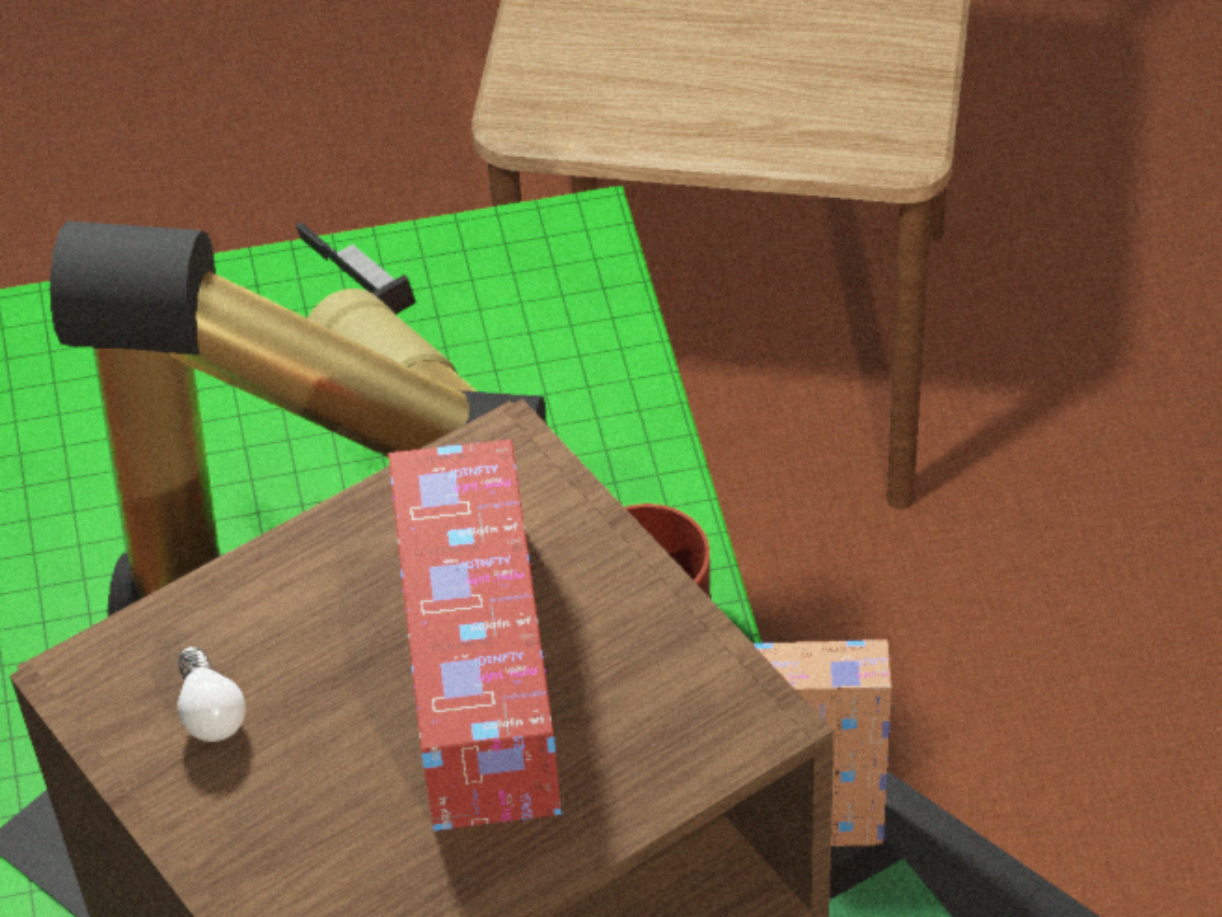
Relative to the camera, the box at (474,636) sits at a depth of 5.5 feet.
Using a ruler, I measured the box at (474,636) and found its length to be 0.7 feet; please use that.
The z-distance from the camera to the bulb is 5.4 feet.
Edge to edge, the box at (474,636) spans 0.2 feet.
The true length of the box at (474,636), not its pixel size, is 0.7 feet.
